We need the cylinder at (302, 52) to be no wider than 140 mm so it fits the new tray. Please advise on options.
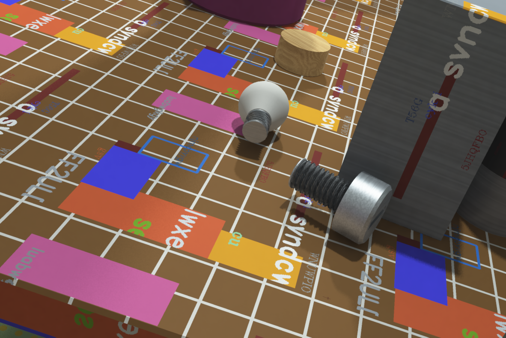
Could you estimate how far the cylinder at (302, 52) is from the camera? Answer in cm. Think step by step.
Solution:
True size ≈ 4.3 cm
Edge pixels: (278, 44), (326, 60)
Apparent size = √((326 - 278)² + (60 - 44)²) = 51 px
Focal length ≈ 610 px
Distance from the camera = focal length × true size / apparent size = 610 × 4.3 / 51 = 51.4 cm
